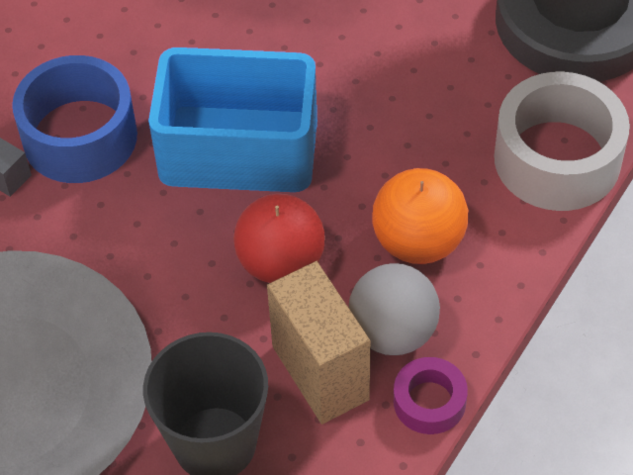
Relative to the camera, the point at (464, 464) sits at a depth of 2.076m.
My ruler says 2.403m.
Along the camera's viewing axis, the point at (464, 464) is 2.403m out.
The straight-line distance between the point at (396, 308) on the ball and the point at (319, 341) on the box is 0.083m.
